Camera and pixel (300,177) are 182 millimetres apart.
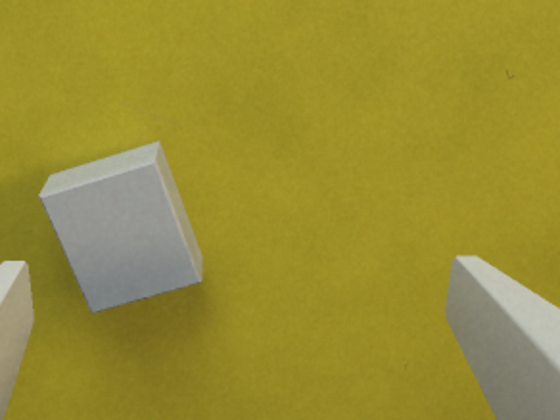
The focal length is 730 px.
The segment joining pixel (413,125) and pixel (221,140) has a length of 46 millimetres.
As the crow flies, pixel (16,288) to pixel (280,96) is 79 millimetres.
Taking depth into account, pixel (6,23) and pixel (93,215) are 48 millimetres apart.
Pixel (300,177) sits 182 millimetres from the camera.
